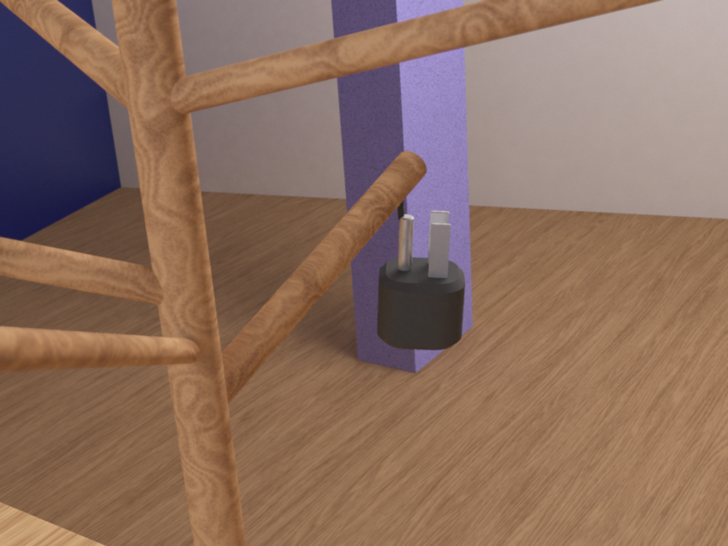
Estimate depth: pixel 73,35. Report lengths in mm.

It's roughly 279 millimeters from the lens.

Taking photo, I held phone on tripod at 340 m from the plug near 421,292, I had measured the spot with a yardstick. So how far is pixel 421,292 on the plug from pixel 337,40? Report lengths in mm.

The distance is about 125 millimeters.

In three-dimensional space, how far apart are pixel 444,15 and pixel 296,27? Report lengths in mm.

3600 millimeters

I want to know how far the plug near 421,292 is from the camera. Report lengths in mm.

Roughly 338 millimeters. The 340 m figure must have the wrong number or unit.

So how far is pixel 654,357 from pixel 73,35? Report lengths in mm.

Estimated: 2410 millimeters.

